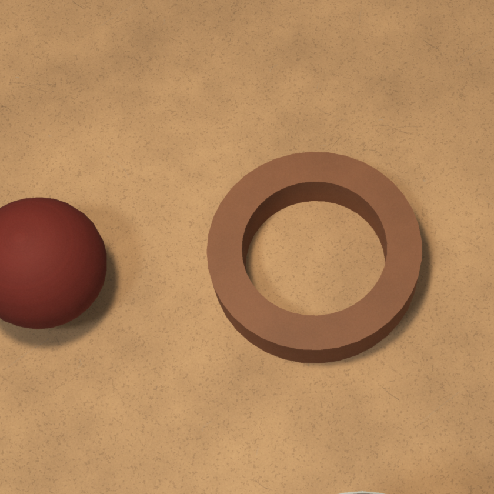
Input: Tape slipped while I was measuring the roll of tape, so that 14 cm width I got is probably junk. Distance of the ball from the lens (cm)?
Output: ~45 centimeters
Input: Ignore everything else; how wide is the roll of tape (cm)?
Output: ~11.1 centimeters
